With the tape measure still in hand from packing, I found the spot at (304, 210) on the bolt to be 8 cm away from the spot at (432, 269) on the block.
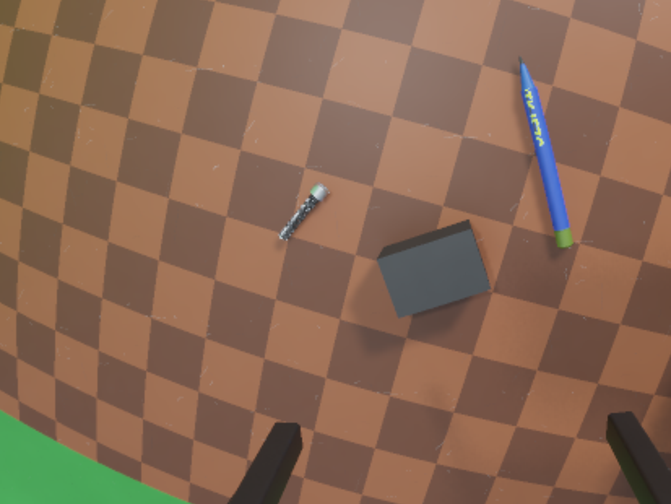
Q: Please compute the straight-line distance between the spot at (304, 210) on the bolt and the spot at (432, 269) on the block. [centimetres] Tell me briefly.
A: I get 8 cm.
